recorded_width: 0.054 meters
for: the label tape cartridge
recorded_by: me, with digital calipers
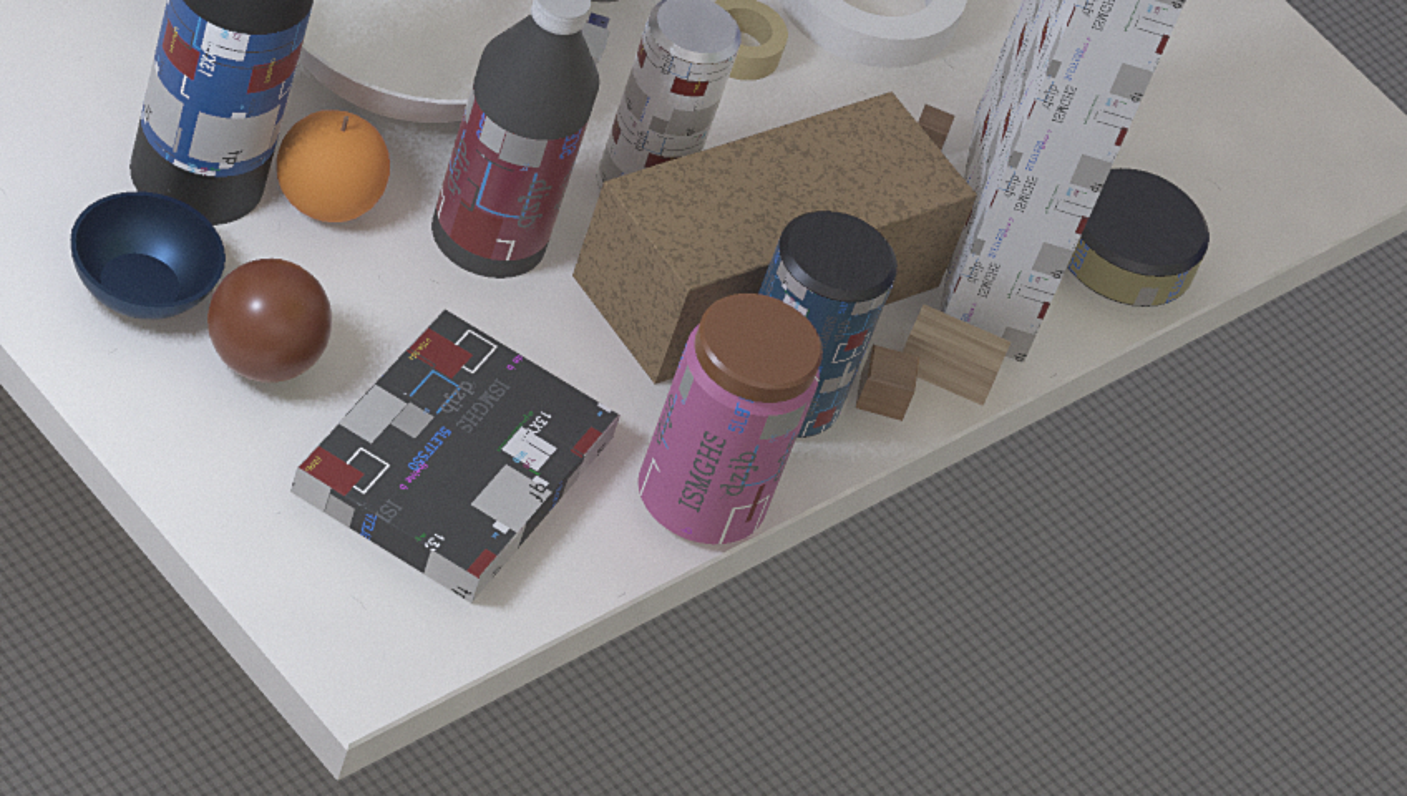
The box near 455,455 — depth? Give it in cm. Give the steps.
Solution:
Physical size ≈ 12.0 cm
Edges: (374, 384), (538, 524)
Size in the image = √((538 − 374)² + (524 − 384)²) = 216 px
Focal length ≈ 4780 px
Depth = focal length × physical size ÷ size in the image = 4780 × 12.0 ÷ 216 = 265.6 cm
